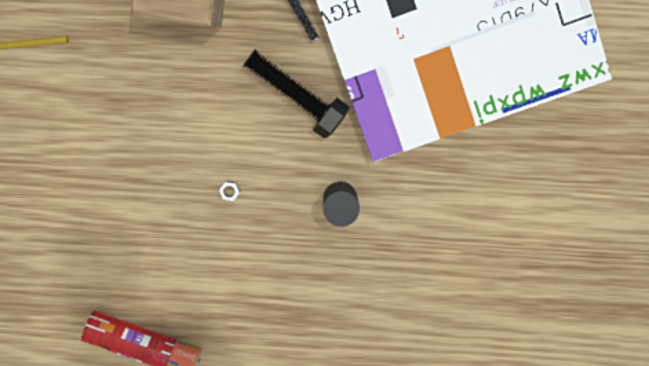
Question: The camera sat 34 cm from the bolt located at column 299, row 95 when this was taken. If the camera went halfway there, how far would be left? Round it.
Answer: 17 cm

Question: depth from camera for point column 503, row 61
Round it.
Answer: 34 cm

